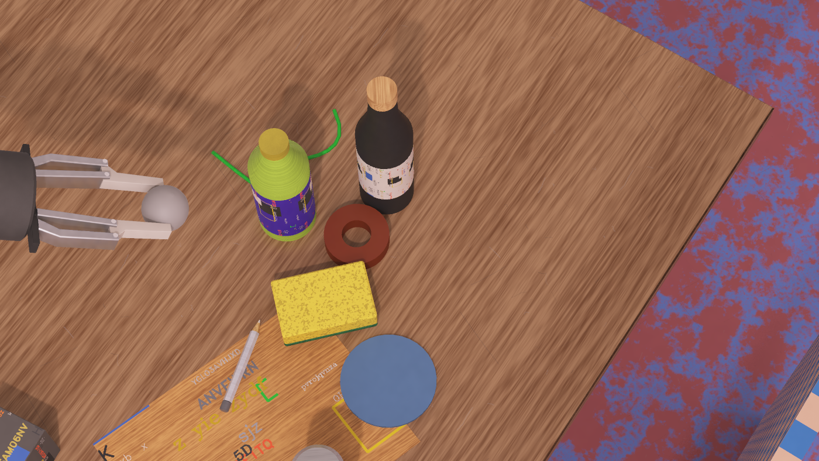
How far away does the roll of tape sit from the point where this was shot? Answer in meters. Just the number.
1.73

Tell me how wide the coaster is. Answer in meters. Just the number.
0.1

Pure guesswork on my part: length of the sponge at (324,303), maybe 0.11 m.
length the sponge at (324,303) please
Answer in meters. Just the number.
0.1

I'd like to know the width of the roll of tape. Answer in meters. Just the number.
0.07

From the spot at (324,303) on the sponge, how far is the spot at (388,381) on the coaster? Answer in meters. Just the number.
0.11

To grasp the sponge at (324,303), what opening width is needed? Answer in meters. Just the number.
0.07

